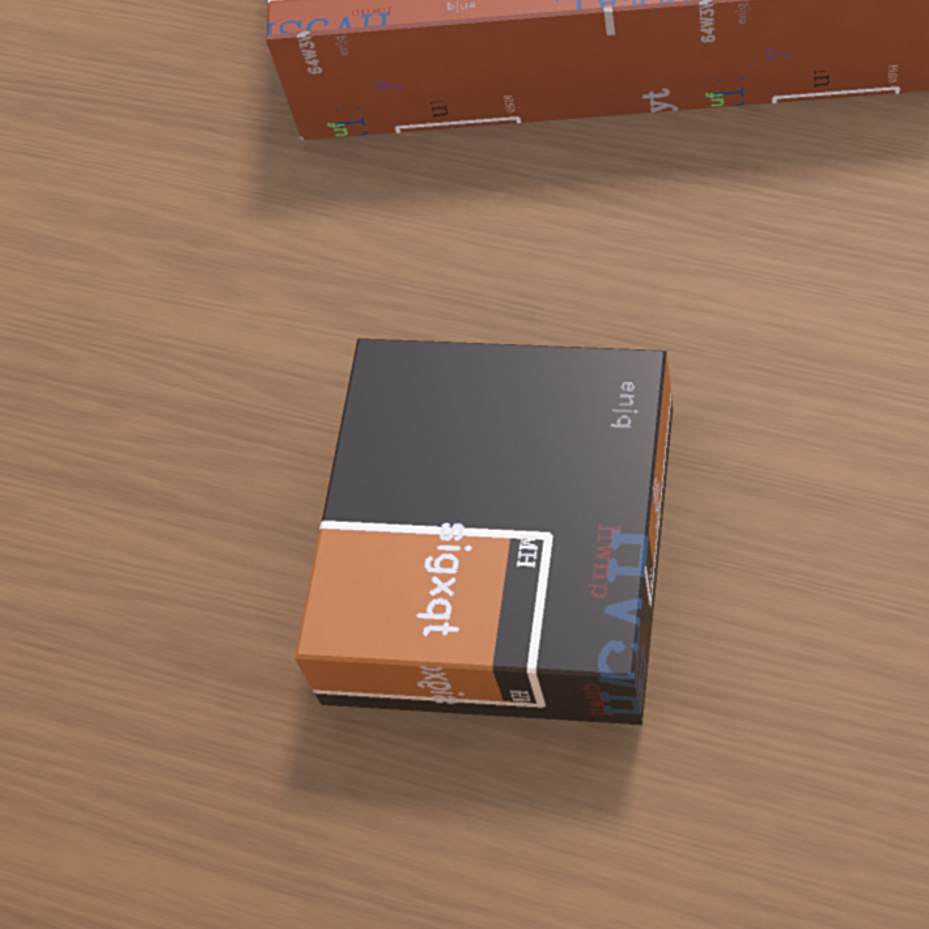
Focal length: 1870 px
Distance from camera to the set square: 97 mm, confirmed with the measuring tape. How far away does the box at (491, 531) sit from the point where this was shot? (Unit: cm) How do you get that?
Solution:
Physical size ≈ 7.4 cm
Endpoints: (322, 517), (660, 538)
Apparent size = √((660 - 322)² + (538 - 517)²) = 339 px
Distance from the camera = focal length · physical size / apparent size = 1870 · 7.4 / 339 = 40.8 cm
